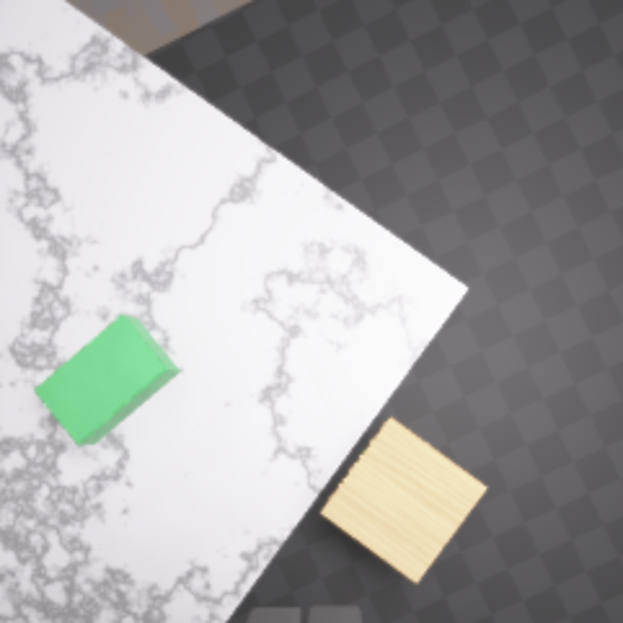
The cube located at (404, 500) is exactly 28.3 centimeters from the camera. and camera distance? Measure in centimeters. According to the information above, 28.3 cm.
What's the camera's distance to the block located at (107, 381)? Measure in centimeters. That's 34.9 cm.
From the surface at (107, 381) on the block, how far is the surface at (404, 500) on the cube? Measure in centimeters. 18.3 cm
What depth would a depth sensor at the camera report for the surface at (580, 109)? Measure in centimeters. That's 36.6 cm.
